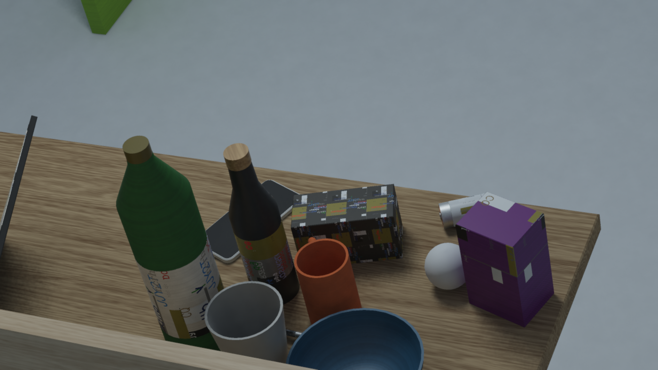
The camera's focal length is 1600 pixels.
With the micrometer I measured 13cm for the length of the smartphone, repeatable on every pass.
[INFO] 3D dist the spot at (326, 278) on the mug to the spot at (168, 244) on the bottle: 19cm
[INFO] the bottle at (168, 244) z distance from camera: 181cm
